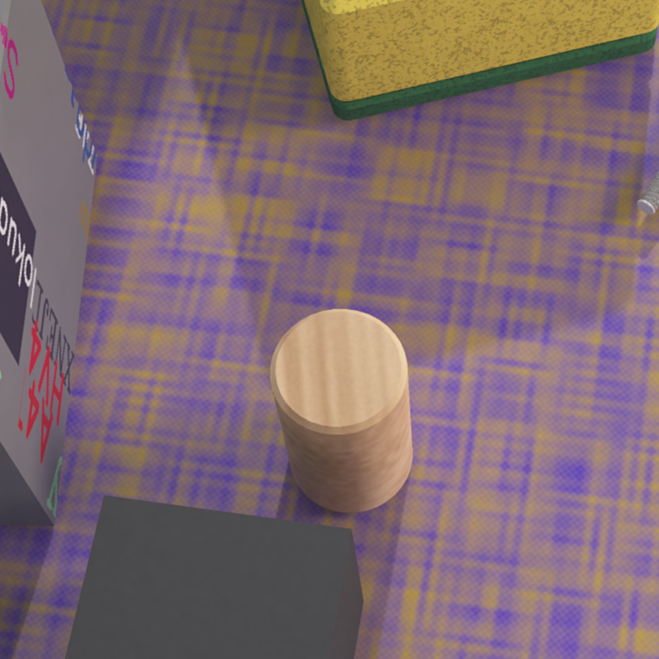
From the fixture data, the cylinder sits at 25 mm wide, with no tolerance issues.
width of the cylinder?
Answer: No need to estimate: it's 25 mm.
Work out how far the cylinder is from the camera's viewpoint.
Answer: 329 mm from the camera.
